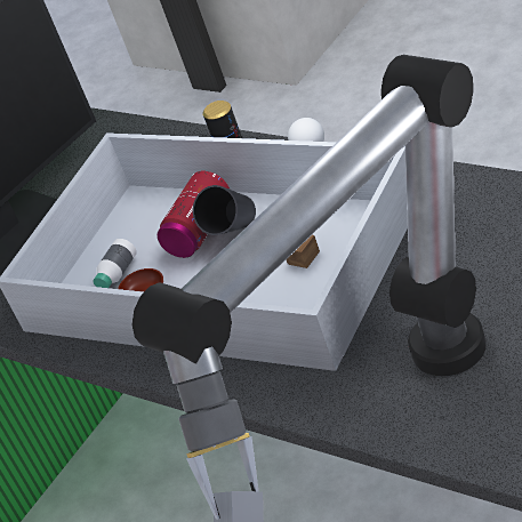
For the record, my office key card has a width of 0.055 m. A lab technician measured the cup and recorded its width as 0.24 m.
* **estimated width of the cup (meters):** 0.24
